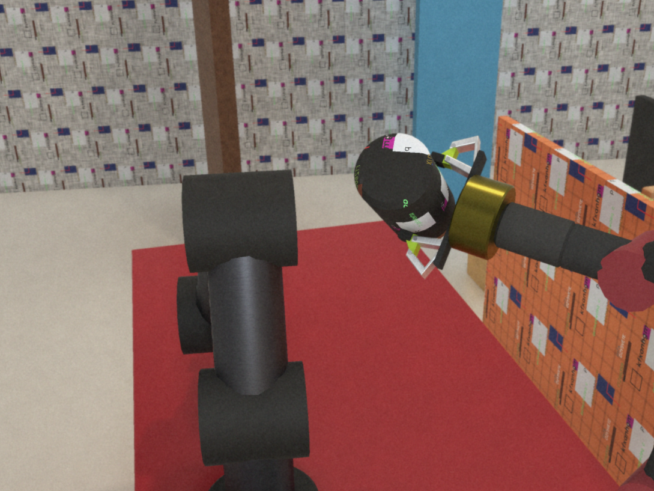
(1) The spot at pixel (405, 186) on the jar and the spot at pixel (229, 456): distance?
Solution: 31.9 cm
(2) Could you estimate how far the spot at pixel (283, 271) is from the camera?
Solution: 141.6 cm
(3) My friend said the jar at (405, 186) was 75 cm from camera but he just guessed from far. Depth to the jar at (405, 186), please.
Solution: 69.9 cm
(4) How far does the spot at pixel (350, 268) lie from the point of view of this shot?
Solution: 142.1 cm
